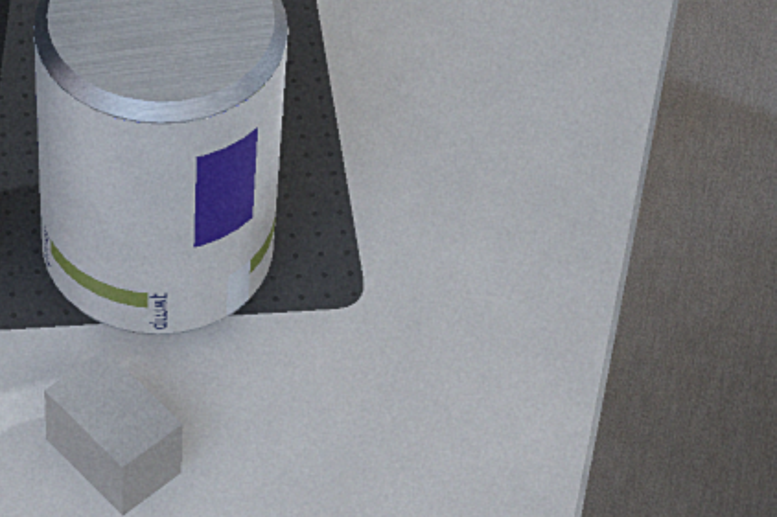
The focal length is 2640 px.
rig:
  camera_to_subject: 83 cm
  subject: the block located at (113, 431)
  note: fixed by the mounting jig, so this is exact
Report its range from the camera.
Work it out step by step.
Depth = 83.0 cm (your figure)
So the depth is 83.0 cm.
